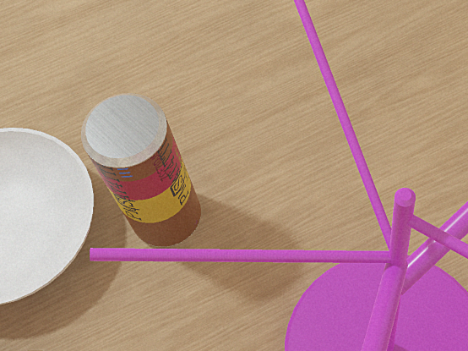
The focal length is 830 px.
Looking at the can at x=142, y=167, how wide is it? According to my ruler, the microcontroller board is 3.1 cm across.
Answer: 5.1 cm.
